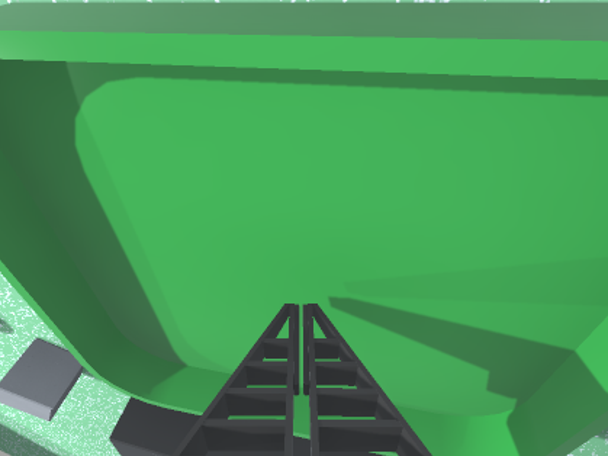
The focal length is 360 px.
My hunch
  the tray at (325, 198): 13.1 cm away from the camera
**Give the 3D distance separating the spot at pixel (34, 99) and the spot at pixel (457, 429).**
About 19.1 cm

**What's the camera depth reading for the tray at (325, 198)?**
About 9.4 cm

